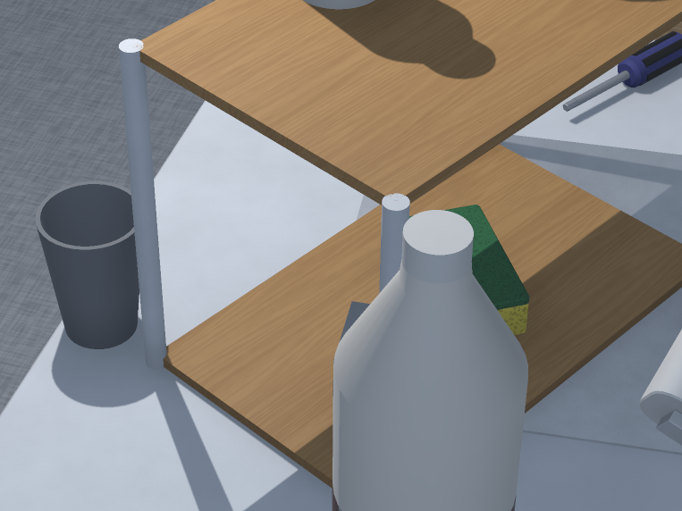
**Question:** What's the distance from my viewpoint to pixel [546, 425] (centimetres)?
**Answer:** 112.2 cm.

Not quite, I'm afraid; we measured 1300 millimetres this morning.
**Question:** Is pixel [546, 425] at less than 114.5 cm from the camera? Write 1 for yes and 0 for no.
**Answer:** 0

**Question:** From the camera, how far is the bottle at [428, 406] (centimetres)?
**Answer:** 91.9 cm.

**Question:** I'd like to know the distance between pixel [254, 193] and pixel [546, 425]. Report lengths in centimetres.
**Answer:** 34.2 cm.

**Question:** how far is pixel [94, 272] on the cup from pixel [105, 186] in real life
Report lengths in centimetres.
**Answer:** 7.4 cm.

